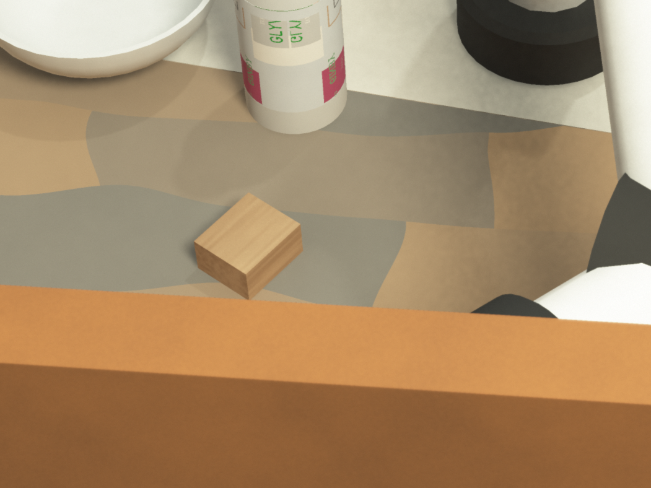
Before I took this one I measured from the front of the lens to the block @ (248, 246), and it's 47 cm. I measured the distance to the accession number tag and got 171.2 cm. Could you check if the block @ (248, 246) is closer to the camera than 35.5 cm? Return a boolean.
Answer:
False
